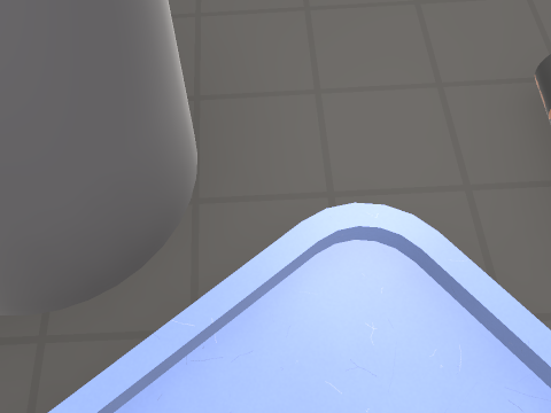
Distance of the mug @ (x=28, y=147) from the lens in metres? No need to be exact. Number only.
0.09
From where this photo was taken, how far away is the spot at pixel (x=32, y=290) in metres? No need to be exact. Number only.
0.12
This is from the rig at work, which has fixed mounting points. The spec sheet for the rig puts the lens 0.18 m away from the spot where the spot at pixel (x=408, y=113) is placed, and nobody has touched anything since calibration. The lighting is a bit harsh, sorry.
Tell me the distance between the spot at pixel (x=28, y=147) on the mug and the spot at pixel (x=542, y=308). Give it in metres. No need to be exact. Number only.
0.13
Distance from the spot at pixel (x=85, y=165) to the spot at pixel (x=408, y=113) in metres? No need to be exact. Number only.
0.11
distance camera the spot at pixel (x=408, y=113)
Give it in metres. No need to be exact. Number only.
0.18
